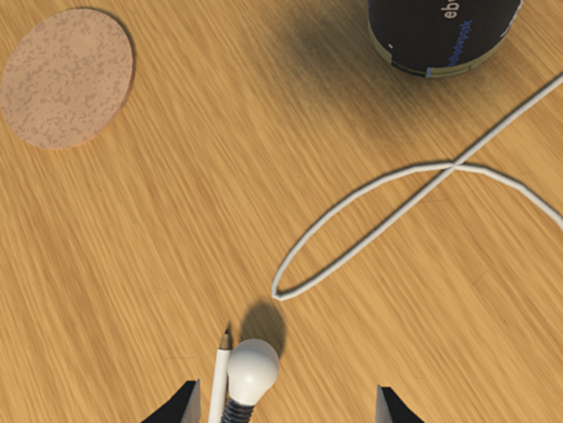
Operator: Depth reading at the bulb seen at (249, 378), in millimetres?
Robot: About 192 mm
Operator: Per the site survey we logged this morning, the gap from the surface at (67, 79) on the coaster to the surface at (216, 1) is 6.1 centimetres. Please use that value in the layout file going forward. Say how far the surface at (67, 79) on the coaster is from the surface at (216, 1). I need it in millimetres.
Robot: 61 mm
